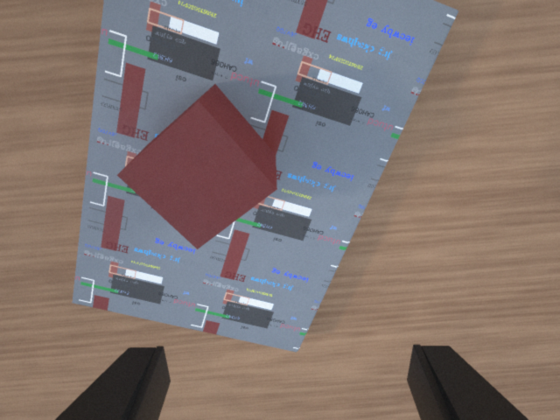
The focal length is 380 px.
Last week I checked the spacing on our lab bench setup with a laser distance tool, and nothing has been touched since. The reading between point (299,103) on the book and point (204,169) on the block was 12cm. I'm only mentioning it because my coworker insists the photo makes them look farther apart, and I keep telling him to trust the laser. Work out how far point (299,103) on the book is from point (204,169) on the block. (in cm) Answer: 12 cm
